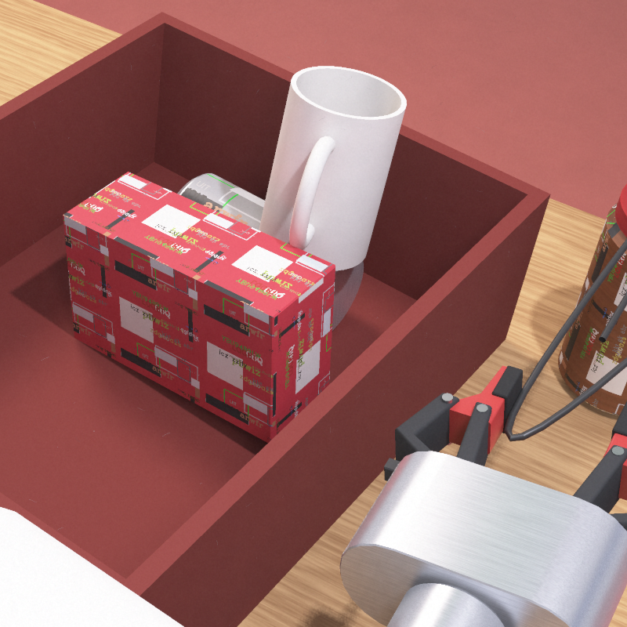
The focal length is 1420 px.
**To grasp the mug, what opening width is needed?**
6.6 cm.

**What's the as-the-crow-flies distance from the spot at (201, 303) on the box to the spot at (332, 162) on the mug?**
11 cm.

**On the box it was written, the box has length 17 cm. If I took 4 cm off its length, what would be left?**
13 cm.

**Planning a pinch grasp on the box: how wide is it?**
10.9 cm.

